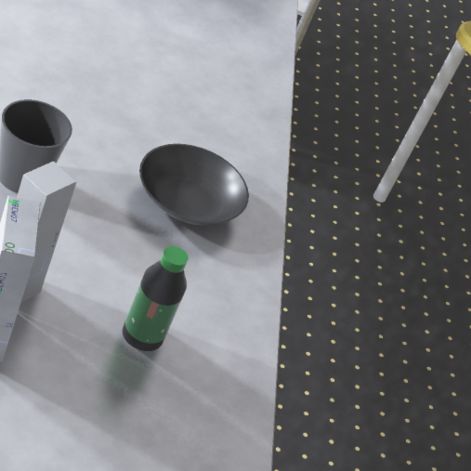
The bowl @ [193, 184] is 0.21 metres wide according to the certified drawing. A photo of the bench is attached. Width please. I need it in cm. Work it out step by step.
Actual size = 21.0 cm (from the question)
No estimate is needed, so the answer is 21.0 cm.
